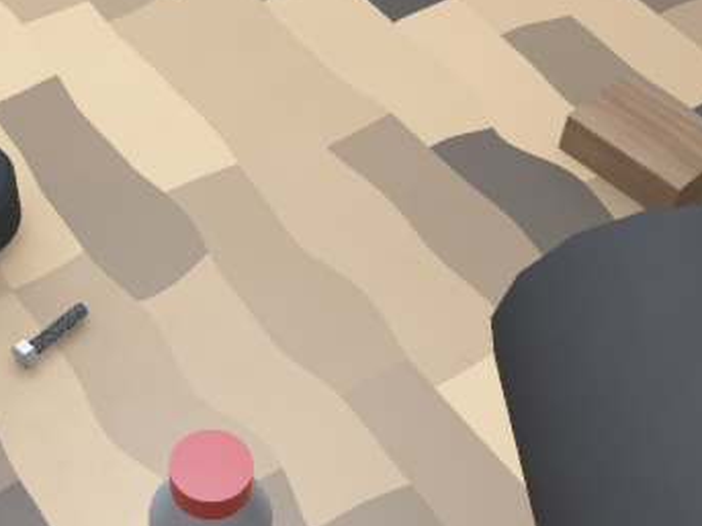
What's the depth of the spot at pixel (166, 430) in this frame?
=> The depth is 599mm.
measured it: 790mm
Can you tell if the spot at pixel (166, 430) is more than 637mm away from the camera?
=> Yes
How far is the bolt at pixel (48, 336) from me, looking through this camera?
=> Depth: 813mm.
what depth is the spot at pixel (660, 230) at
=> Depth: 289mm.
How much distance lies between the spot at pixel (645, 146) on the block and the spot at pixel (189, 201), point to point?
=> 327mm
